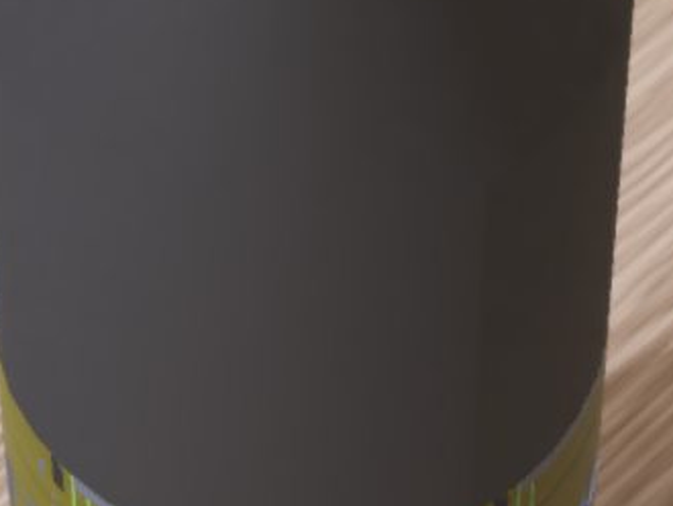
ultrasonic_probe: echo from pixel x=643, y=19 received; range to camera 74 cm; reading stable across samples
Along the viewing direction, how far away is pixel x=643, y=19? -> 74 cm
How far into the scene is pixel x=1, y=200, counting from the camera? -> approx. 52.5 cm
